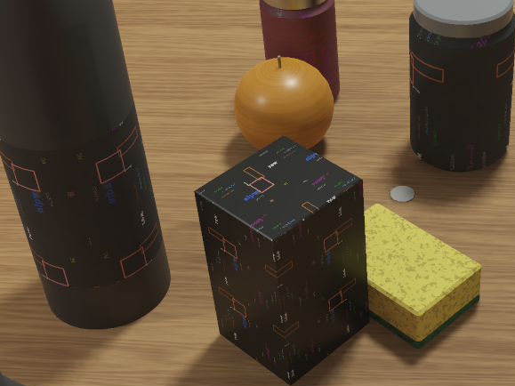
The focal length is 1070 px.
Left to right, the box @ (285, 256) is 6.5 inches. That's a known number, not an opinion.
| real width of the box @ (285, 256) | 6.5 inches |
